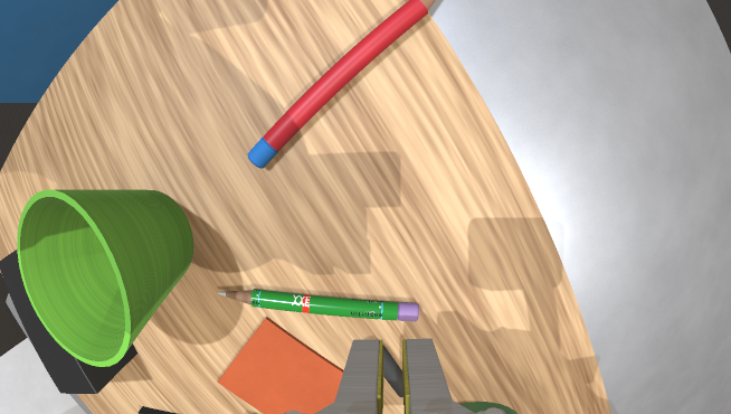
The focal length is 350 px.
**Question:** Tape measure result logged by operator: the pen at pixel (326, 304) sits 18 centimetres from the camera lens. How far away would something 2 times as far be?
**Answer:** 36 centimetres.

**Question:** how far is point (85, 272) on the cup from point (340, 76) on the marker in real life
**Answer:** Approximately 17.8 centimetres.

